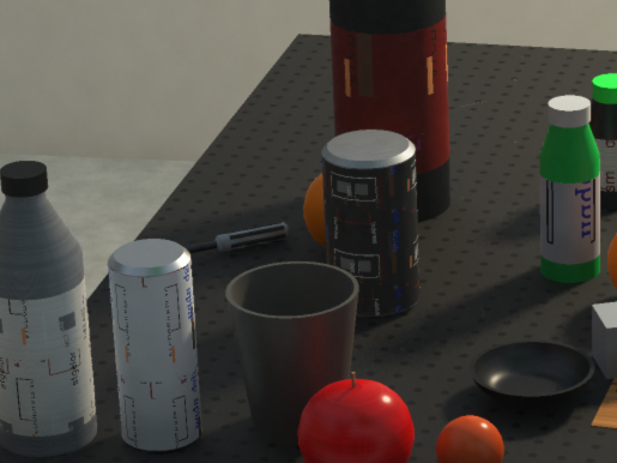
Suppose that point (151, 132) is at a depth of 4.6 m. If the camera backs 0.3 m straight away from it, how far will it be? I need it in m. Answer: It works out to 4.9 m.
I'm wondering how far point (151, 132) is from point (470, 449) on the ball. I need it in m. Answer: It comes to 2.86 m.
